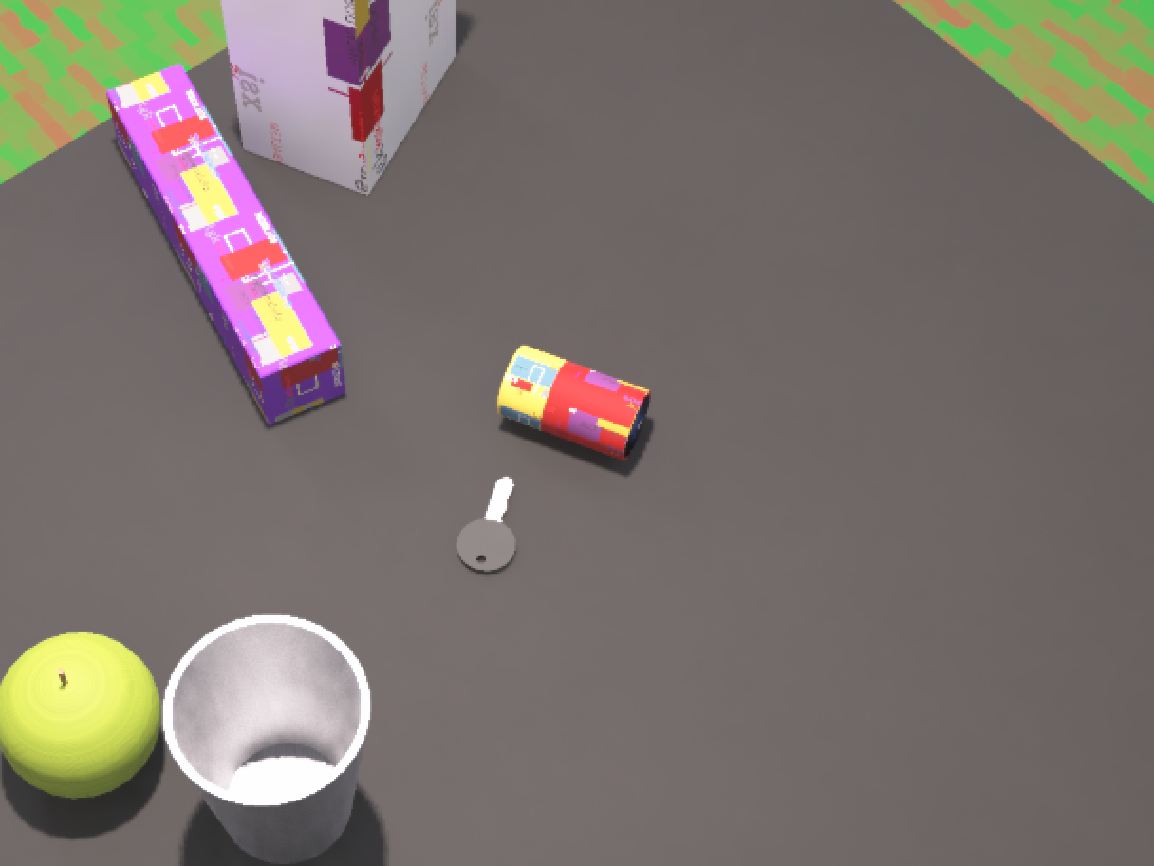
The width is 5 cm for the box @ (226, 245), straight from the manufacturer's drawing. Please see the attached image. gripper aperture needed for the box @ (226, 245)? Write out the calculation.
Real size = 5.0 cm (your figure)
There's nothing to calculate: the width is 5.0 cm.
